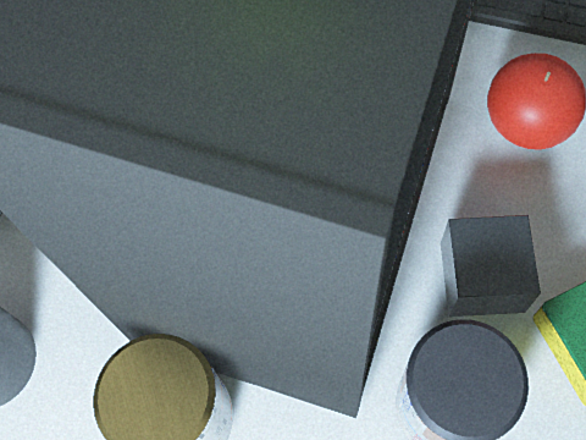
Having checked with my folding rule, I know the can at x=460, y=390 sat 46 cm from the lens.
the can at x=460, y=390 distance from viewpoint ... 46 cm.
